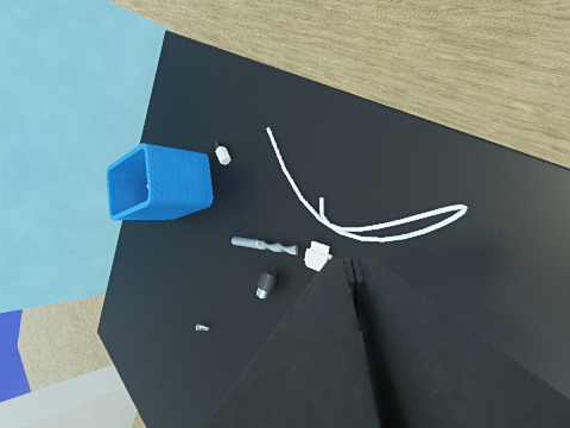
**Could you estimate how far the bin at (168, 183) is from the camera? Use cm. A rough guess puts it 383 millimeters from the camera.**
42.8

